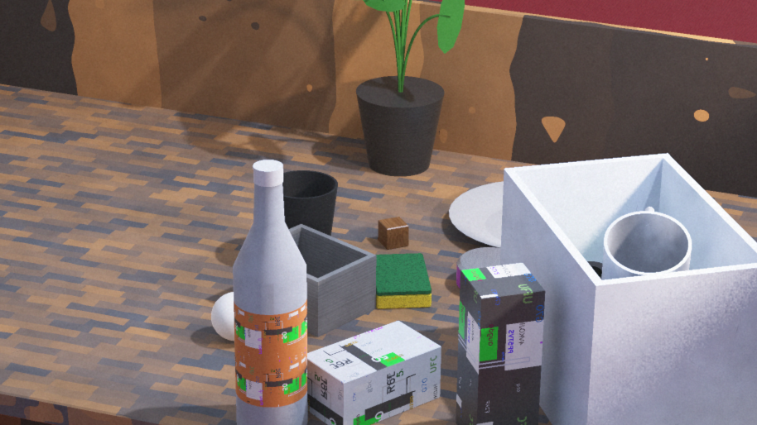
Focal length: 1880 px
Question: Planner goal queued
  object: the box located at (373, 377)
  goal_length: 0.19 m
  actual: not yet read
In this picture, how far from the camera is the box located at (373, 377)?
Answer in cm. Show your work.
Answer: True size ≈ 15.4 cm
Edges: (307, 400), (440, 352)
Apparent size = sqrt((440 - 307)^2 + (400 - 352)^2) = 141 px
Depth = focal length * true size / apparent size = 1880 * 15.4 / 141 = 205.3 cm
